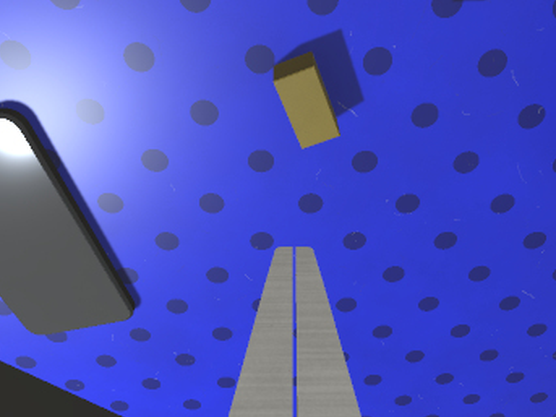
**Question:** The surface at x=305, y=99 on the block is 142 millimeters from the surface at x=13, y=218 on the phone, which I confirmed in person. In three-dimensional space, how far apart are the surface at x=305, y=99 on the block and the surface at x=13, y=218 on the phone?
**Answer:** 142 millimeters

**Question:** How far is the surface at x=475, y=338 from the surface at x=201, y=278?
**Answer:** 165 millimeters

